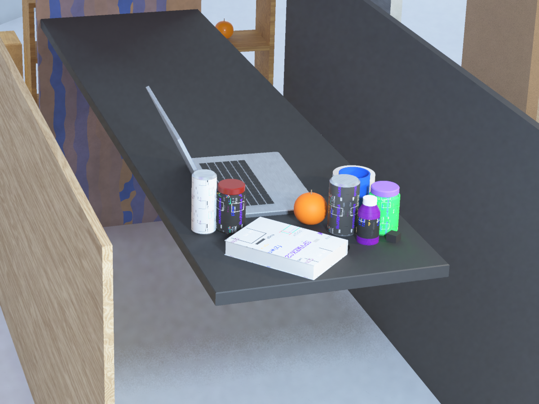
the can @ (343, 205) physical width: 0.06 m
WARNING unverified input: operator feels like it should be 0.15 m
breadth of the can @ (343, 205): 0.06 m
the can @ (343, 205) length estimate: 0.13 m
